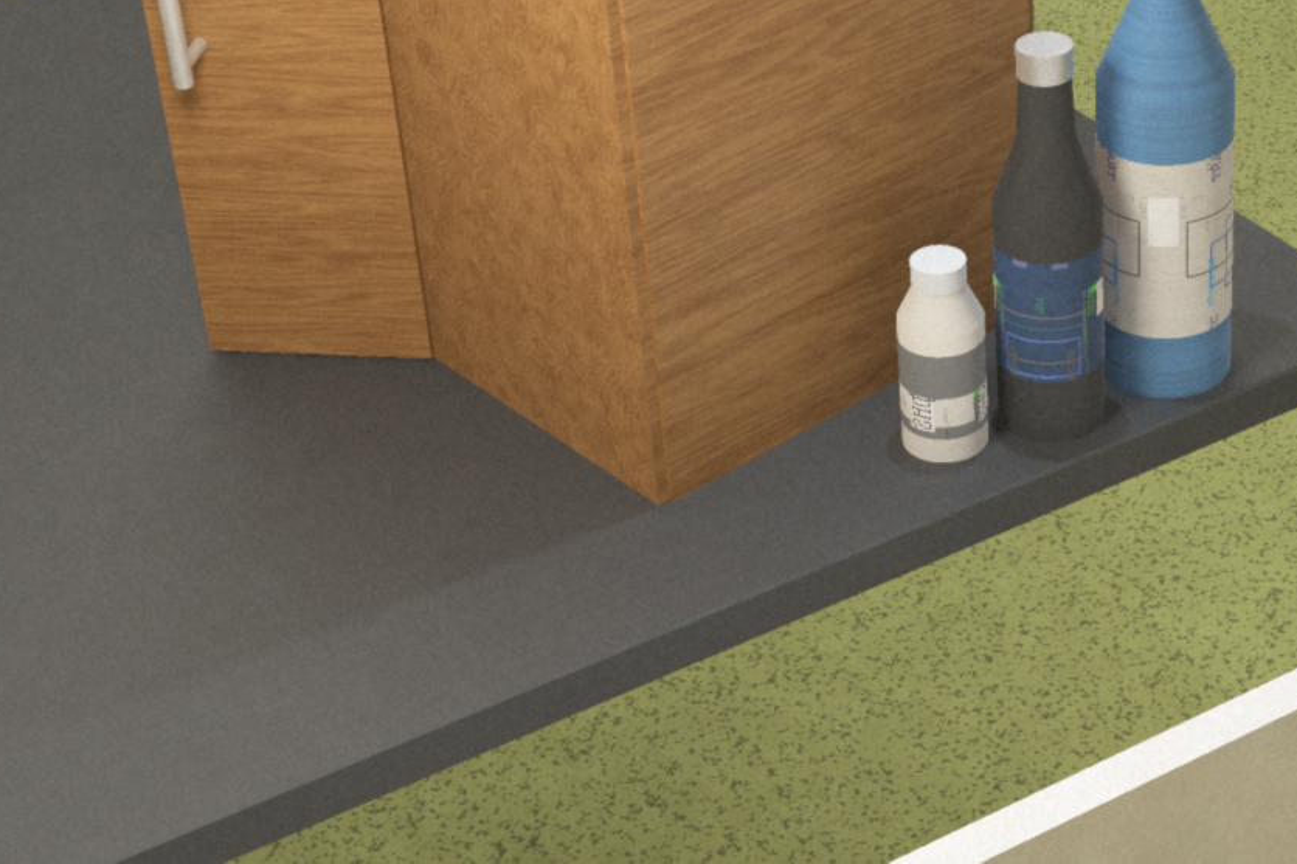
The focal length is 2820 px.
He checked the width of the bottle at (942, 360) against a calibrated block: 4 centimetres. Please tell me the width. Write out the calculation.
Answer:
Real span = 4.0 cm (as stated)
No estimate is needed, so the answer is 4.0 cm.
